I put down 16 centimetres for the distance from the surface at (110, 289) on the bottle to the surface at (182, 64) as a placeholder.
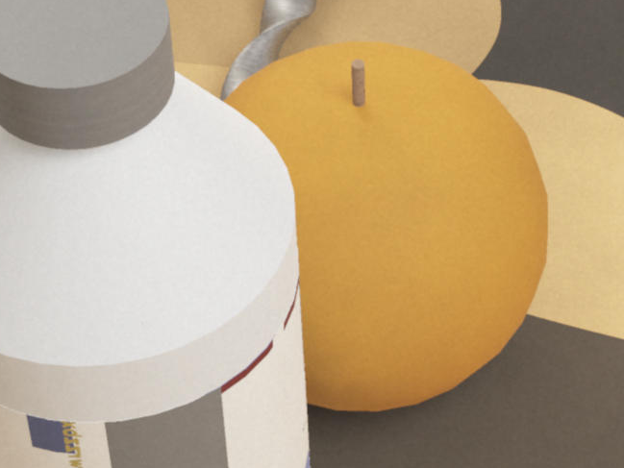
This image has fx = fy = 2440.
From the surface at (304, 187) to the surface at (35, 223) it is 9 centimetres.
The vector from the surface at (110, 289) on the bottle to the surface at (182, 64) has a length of 20 centimetres.
